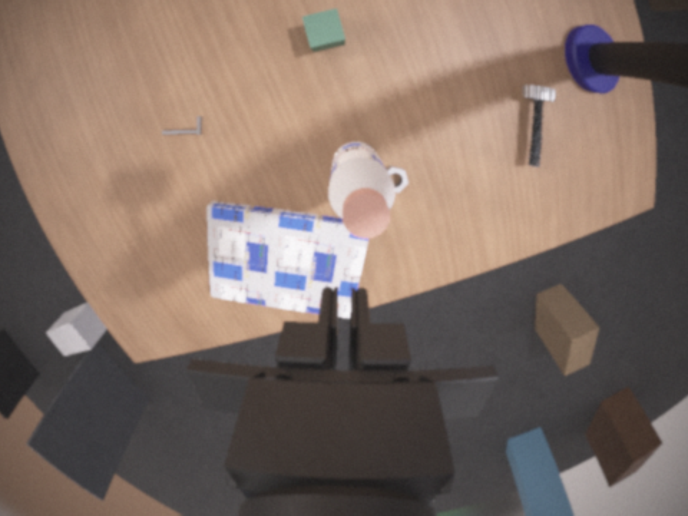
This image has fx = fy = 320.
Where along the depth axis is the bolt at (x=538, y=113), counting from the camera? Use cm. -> Around 28 centimetres
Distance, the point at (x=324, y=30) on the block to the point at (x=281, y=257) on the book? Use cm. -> Around 25.4 centimetres
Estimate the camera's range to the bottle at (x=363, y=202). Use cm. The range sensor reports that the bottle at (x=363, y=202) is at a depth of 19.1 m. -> 19.1 m can't be right. It looks like about 19.1 centimetres.
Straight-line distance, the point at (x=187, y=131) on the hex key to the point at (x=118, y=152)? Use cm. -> Around 11.3 centimetres
